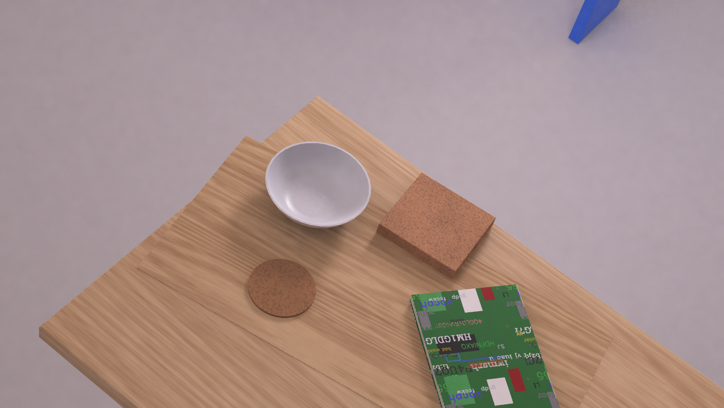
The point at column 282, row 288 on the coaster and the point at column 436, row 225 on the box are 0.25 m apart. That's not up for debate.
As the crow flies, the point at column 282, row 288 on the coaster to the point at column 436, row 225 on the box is 0.25 m.
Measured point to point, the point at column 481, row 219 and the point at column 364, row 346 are 0.28 m apart.
